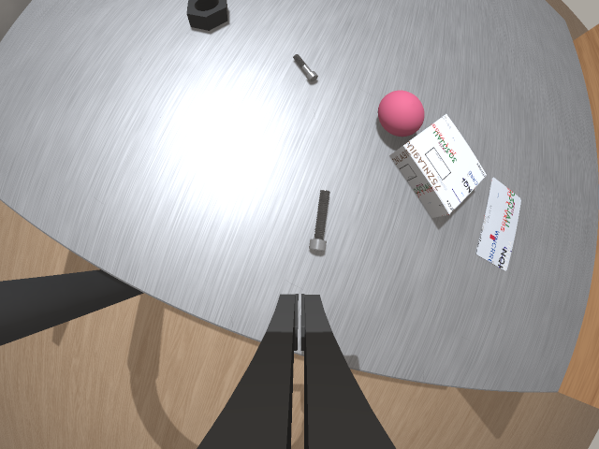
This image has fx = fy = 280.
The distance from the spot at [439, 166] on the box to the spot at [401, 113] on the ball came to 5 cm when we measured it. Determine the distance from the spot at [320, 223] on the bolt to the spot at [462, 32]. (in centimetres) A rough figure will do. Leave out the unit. 31
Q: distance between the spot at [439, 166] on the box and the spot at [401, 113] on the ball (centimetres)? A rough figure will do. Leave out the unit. 5
